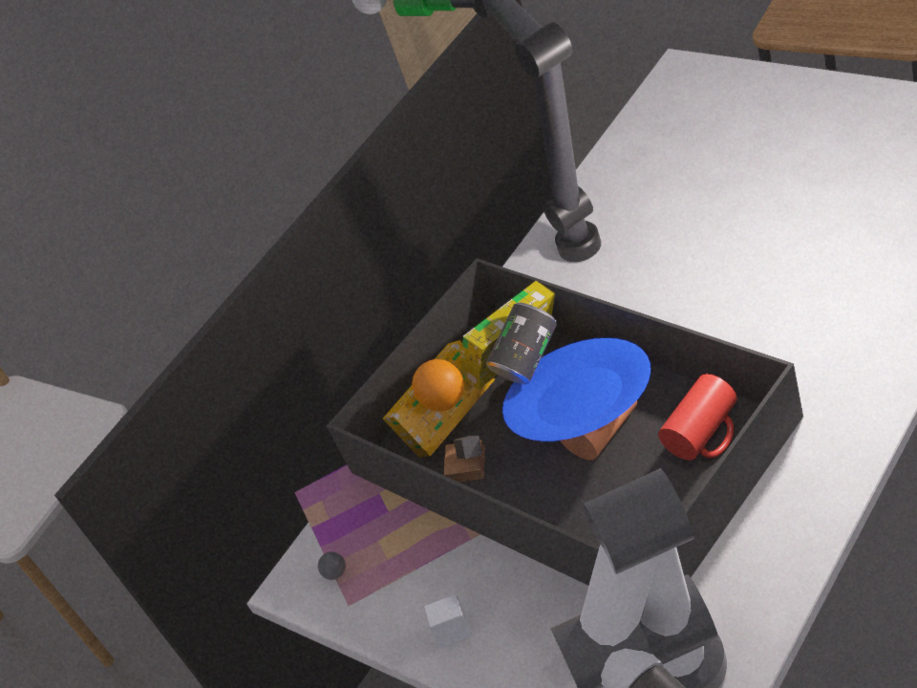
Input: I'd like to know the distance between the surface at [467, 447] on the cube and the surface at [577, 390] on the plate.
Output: 19 centimetres
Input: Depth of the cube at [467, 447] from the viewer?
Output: 226 centimetres
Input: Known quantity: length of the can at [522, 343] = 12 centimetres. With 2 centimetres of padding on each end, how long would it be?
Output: 16 centimetres
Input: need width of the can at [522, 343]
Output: 7 centimetres
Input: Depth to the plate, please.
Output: 230 centimetres
